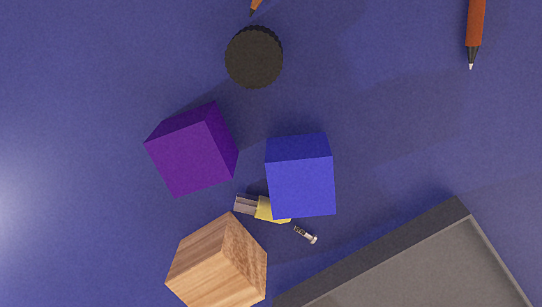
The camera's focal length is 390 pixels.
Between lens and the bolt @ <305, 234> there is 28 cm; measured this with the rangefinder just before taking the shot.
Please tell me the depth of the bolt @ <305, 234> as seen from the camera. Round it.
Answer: 28 cm.
